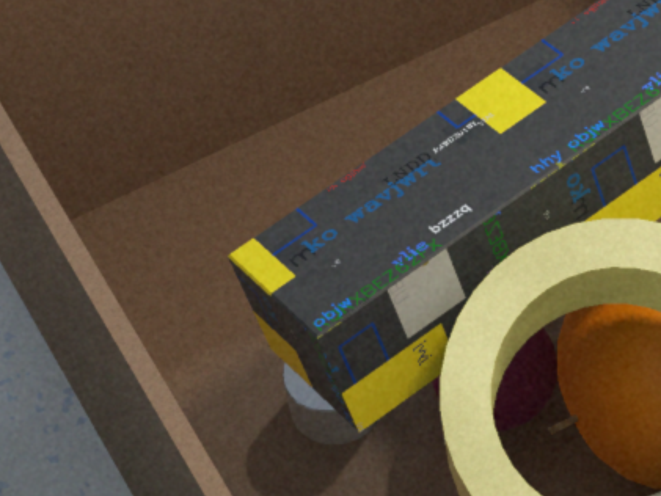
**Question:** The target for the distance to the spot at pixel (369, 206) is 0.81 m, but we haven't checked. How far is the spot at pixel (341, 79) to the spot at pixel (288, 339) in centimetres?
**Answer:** about 22.4 cm

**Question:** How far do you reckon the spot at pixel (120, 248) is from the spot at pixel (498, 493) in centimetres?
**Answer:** about 26.8 cm

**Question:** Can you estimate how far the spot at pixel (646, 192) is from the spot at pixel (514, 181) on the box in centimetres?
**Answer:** about 4.8 cm

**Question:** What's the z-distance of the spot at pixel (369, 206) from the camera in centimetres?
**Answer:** about 92.2 cm

